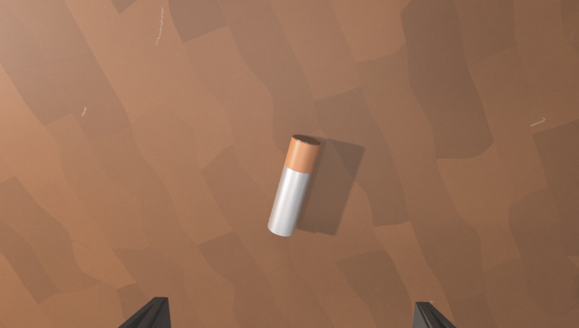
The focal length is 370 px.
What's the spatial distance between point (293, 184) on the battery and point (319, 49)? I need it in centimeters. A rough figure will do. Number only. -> 6
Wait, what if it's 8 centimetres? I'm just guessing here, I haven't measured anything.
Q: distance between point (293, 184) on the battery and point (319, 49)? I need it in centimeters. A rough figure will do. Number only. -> 6
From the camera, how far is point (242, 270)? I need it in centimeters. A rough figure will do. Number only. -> 21
